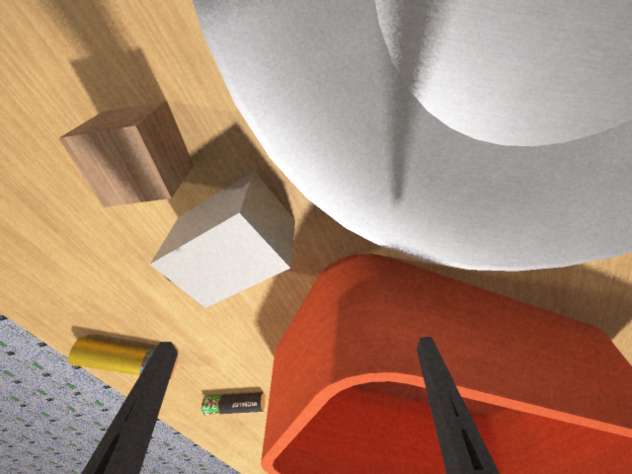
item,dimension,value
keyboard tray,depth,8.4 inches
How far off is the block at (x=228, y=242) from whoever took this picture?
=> 5.2 inches.
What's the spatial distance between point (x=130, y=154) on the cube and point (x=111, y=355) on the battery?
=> 6.6 inches.
